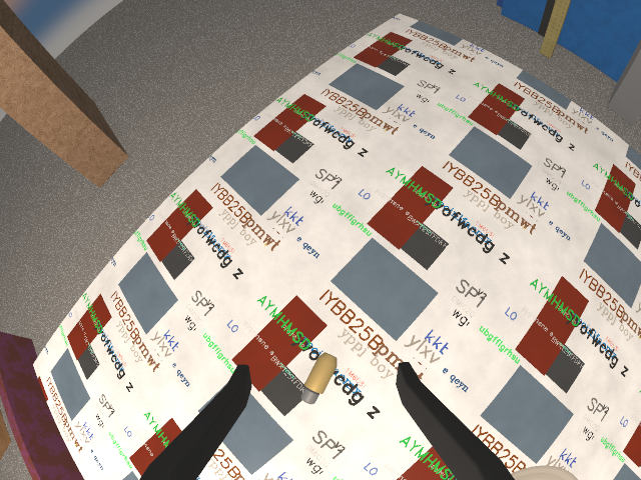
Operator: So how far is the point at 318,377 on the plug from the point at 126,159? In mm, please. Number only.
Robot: 1581
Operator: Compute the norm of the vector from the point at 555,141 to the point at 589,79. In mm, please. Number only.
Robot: 1463
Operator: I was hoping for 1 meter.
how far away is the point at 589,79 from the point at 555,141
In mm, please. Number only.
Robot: 1463
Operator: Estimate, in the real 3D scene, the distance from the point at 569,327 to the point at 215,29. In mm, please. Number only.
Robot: 2268
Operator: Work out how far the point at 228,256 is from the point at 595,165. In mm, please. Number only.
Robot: 480
